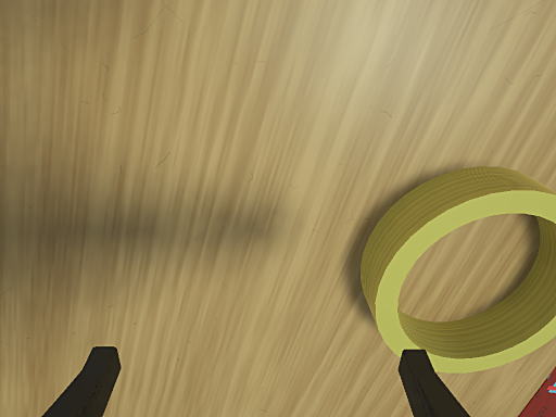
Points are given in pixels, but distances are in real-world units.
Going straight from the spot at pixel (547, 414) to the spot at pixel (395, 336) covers 15.3 cm.
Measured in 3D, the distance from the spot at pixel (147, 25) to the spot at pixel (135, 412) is 19.6 cm.
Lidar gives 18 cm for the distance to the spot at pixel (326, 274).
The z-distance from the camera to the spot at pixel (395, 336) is 16.9 cm.
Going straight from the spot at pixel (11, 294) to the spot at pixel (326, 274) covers 13.5 cm.
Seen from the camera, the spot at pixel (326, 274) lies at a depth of 18 cm.
